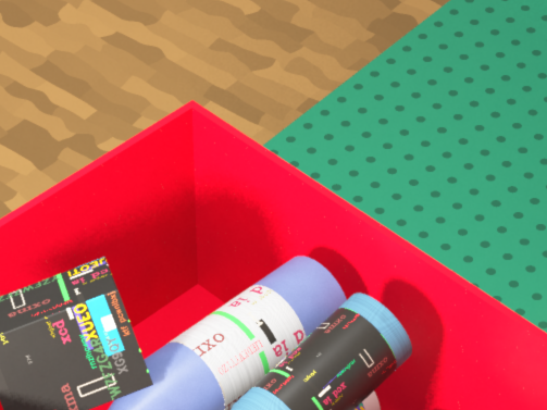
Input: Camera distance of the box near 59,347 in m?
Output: Somewhere near 1.73 metres.
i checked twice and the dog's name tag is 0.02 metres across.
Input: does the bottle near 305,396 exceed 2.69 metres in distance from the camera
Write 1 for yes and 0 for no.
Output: 0
